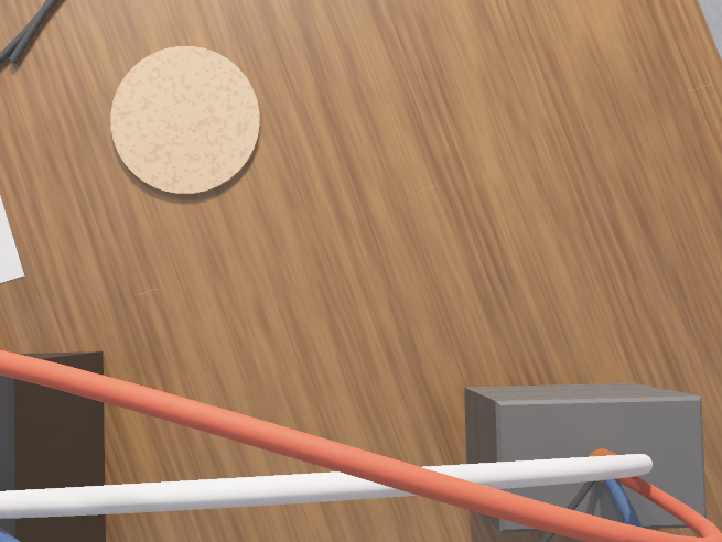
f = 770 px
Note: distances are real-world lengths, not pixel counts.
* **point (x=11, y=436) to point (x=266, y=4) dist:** 30.4 cm
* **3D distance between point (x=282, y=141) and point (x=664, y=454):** 28.1 cm
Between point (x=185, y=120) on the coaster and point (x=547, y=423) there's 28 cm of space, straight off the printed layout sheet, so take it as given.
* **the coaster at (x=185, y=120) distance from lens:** 47.8 cm
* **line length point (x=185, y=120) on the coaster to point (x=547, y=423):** 28 cm
